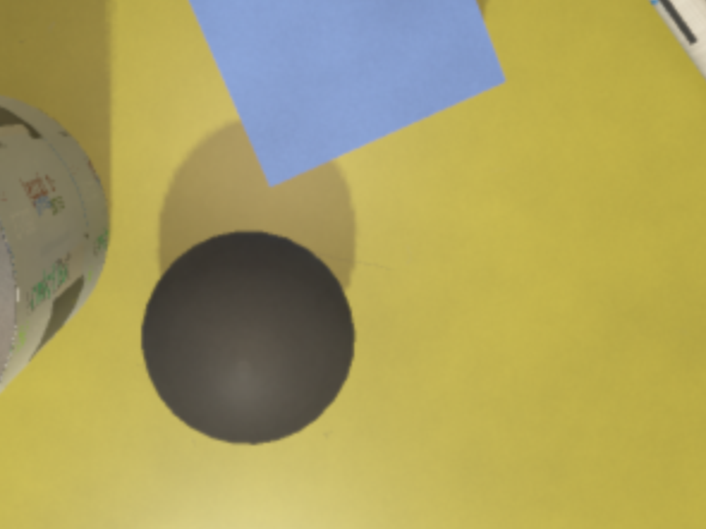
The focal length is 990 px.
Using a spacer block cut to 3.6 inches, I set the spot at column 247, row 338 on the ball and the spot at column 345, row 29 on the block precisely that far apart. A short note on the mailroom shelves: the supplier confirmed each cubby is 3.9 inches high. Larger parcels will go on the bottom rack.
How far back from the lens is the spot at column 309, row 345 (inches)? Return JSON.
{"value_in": 11.3}
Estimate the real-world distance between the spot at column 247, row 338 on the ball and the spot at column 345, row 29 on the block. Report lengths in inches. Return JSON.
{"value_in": 3.6}
